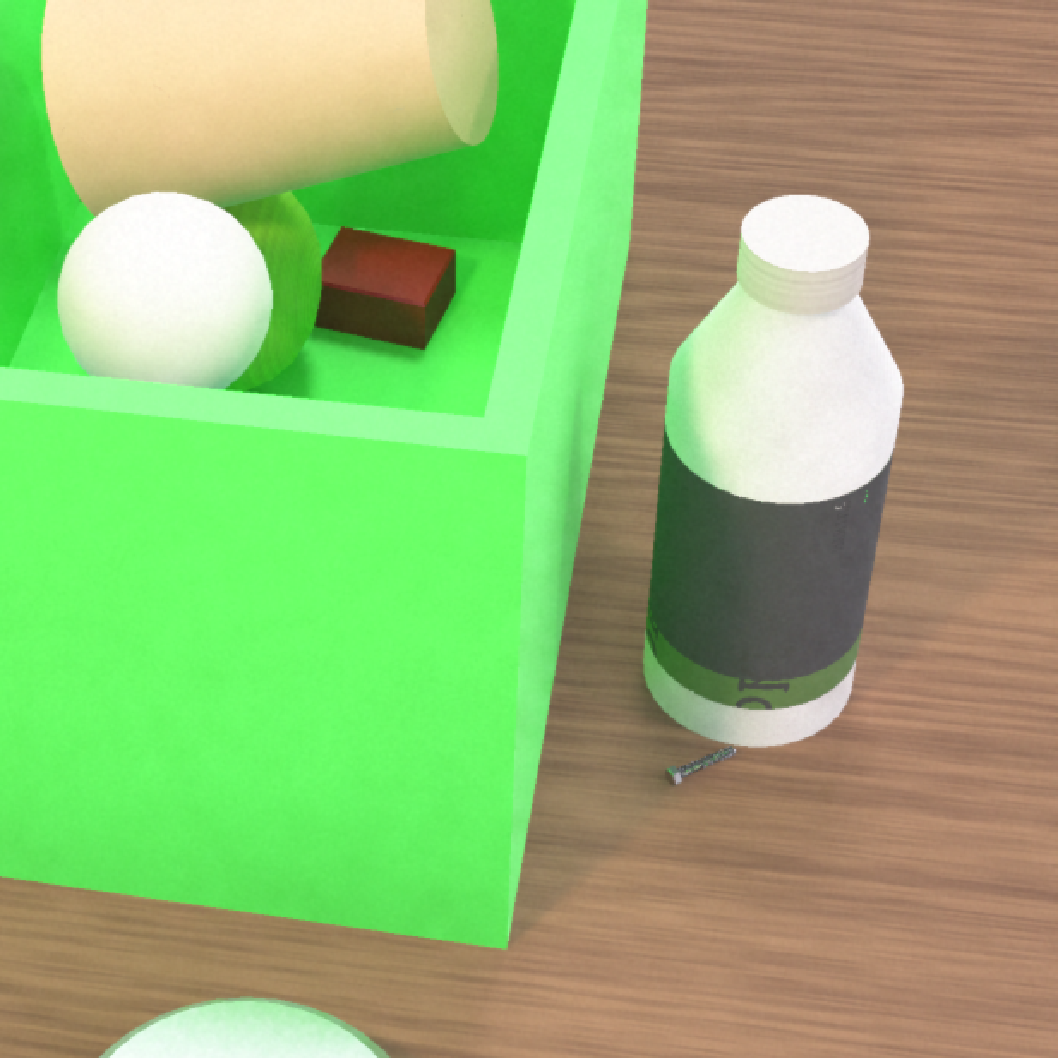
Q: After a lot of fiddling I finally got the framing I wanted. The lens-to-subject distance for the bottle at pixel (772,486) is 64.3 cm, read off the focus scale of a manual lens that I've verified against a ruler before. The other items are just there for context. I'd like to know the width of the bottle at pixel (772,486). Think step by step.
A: Distance ≈ 64.3 cm (from the question)
Edges: (663, 452), (884, 489)
Apparent span = √((884 − 663)² + (489 − 452)²) = 224 px
Focal length ≈ 2540 px
Physical span = distance × apparent span ÷ focal length = 64.3 × 224 ÷ 2540 = 5.7 cm
